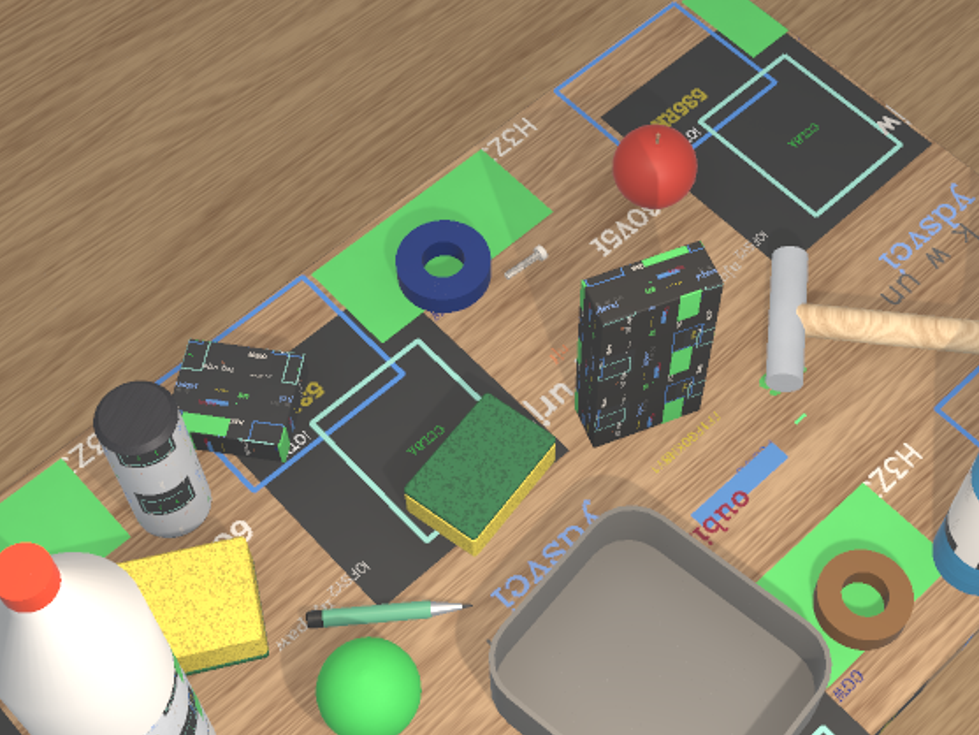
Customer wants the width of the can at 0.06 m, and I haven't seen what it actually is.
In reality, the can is 0.05 m wide.
